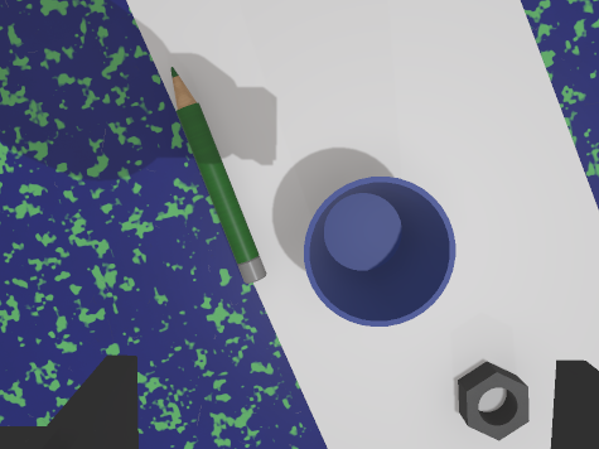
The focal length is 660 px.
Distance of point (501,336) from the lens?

422 mm

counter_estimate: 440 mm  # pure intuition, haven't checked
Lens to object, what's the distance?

422 mm

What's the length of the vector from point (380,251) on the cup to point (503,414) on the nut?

131 mm

